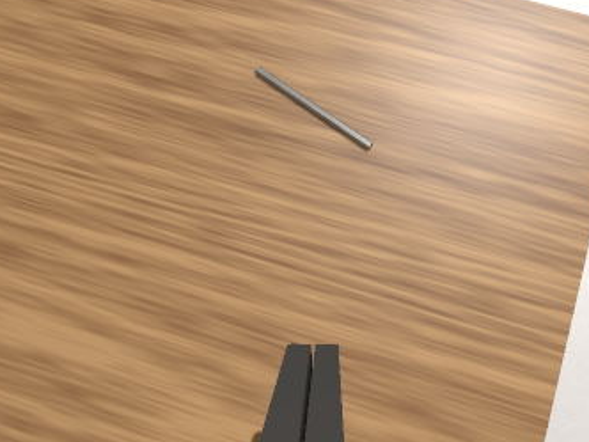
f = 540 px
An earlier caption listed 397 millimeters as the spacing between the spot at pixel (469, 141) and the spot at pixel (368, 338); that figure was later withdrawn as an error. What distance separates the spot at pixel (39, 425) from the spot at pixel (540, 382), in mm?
~167 mm

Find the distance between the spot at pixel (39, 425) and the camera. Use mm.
~196 mm

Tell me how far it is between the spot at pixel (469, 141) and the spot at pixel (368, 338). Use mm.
~77 mm

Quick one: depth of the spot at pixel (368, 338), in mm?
~183 mm

